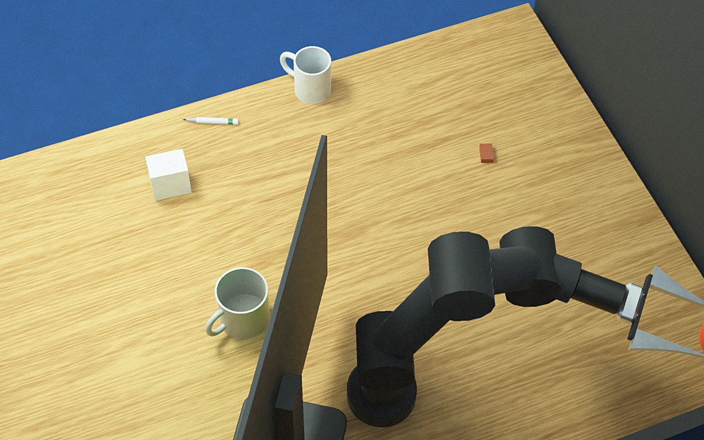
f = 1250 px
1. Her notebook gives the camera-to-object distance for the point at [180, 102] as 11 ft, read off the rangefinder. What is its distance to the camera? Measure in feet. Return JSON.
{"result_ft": 11}
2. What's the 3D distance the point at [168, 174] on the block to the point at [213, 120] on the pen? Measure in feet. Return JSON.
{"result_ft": 0.6}
